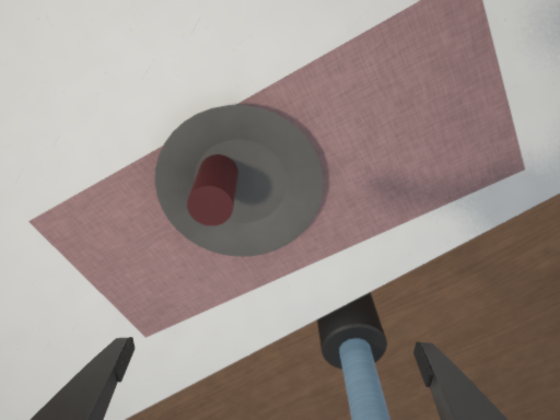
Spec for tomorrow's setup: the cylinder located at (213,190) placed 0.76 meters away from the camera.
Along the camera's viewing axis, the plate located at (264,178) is 0.431 meters out.
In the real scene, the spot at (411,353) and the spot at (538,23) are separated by 1.621 meters, point to point.
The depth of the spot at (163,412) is 1.892 meters.
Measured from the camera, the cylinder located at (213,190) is 0.353 meters away.
